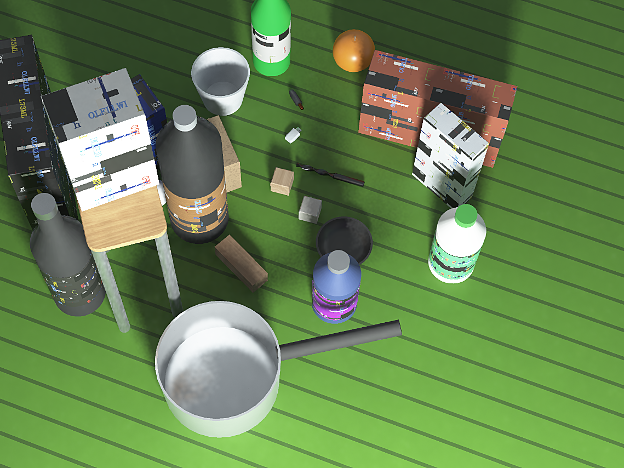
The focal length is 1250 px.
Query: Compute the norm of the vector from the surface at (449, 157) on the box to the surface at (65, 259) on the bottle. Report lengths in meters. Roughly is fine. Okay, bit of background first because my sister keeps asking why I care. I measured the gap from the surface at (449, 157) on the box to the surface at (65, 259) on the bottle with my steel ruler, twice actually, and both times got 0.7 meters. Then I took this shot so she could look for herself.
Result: 0.7 meters.
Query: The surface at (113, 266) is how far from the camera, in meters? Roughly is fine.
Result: 2.3 meters.
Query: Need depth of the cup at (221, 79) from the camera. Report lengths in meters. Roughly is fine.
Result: 2.5 meters.
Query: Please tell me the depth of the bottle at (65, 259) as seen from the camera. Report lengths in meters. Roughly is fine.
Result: 2.1 meters.
